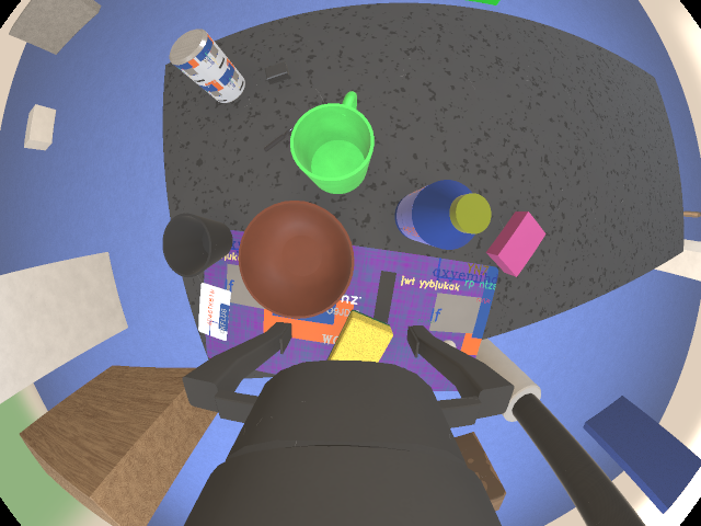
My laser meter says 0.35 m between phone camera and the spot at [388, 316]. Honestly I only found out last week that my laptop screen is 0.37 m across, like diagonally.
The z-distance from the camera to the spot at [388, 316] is 0.35 m.
